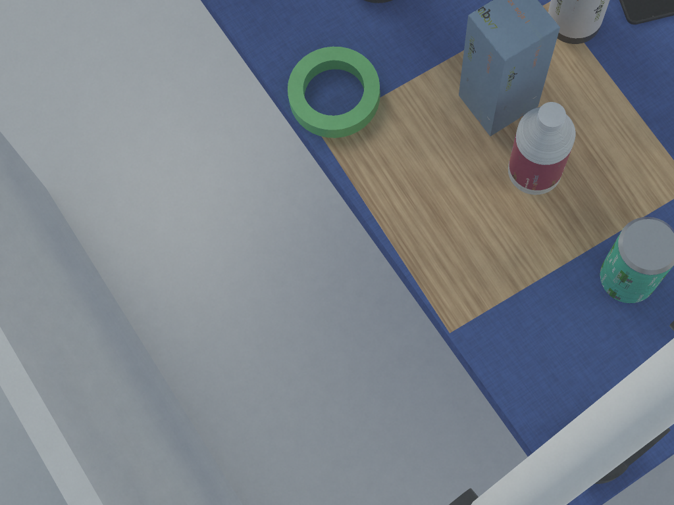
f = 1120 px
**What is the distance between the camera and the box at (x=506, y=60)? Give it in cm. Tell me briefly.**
The box at (x=506, y=60) is at a depth of 119.6 centimetres.

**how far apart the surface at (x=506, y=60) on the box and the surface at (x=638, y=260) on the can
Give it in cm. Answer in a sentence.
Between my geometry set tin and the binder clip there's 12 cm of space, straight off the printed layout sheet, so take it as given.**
Going straight from the surface at (x=506, y=60) on the box to the surface at (x=638, y=260) on the can covers 25.6 centimetres.

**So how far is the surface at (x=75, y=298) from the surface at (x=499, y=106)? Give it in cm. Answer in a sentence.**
A string stretched from the surface at (x=75, y=298) to the surface at (x=499, y=106) would measure 59.6 centimetres.

